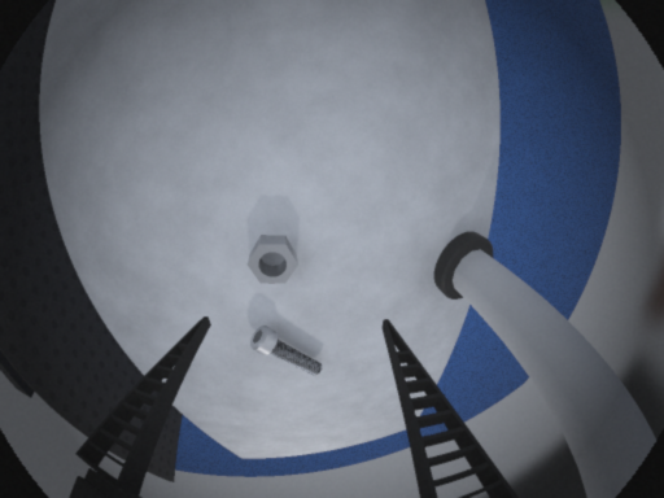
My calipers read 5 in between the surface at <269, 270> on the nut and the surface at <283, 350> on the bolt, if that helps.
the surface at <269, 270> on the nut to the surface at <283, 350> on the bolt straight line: 5 in
